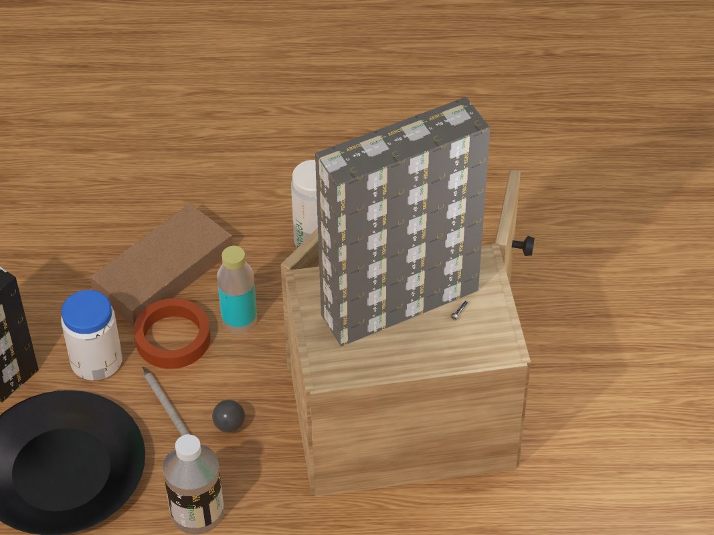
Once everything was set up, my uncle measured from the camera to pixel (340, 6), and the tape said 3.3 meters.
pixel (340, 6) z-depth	3.3 meters
